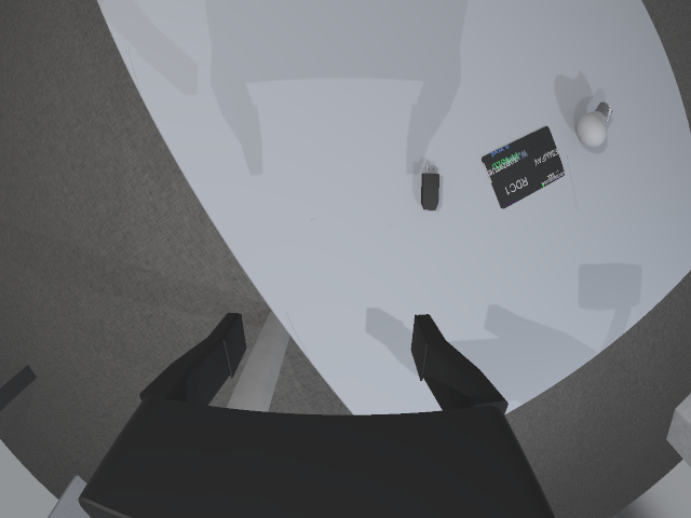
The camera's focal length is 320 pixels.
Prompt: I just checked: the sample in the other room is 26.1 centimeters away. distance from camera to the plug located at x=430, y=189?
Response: Looks like 26.7 centimeters.

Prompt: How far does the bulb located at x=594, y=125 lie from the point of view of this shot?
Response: Approximately 22.2 centimeters.

